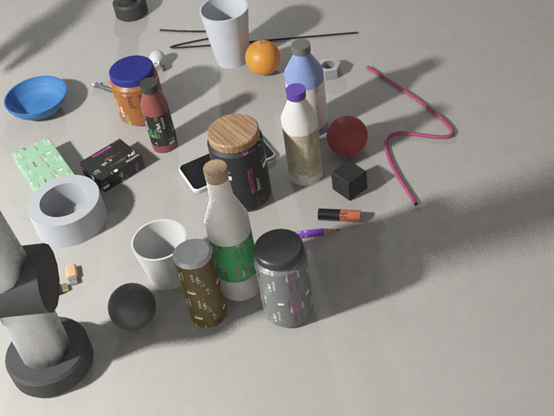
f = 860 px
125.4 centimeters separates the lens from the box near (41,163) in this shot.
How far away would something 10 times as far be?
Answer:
1254 centimeters.
